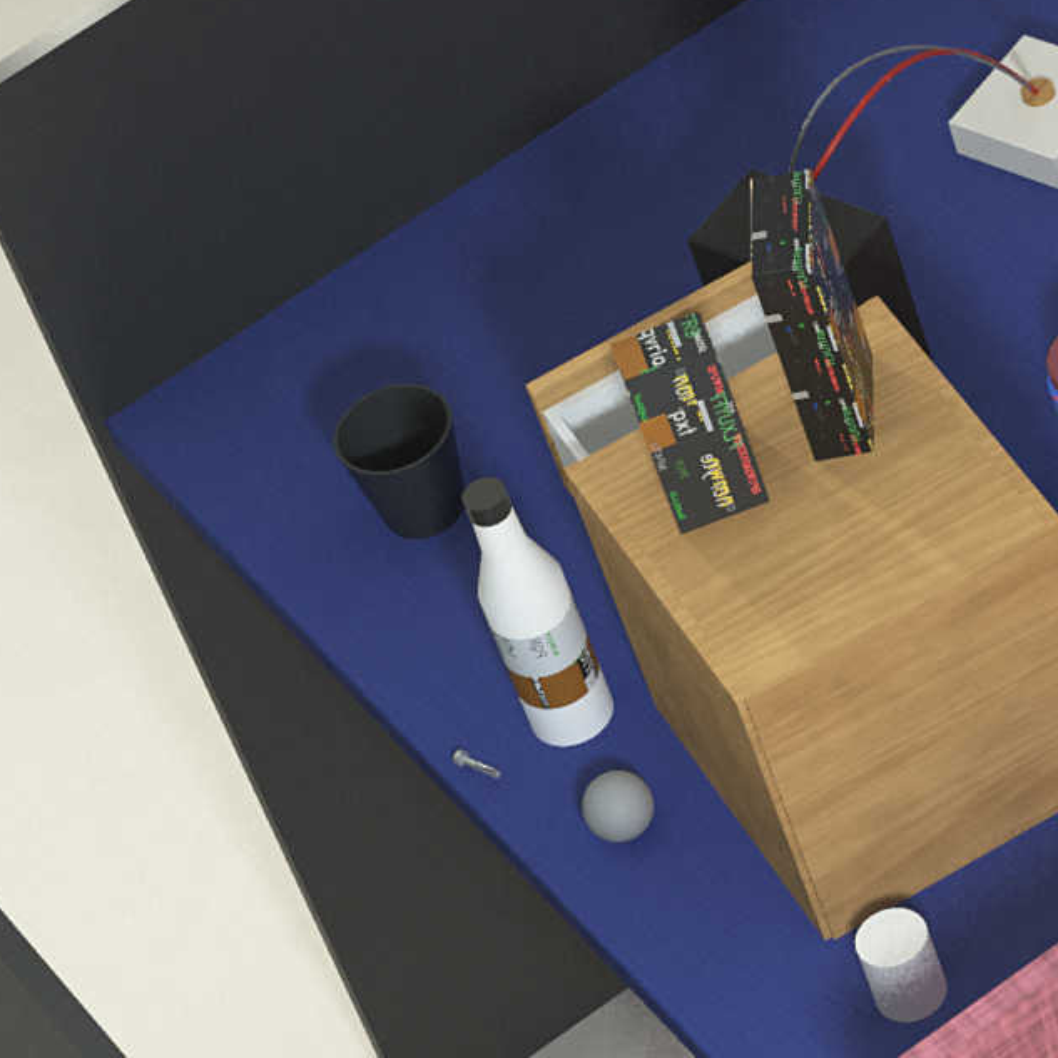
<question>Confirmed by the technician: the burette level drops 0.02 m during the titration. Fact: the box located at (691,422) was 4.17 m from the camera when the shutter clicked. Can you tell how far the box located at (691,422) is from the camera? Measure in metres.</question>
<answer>4.17 m.</answer>
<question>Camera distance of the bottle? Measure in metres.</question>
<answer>4.38 m.</answer>
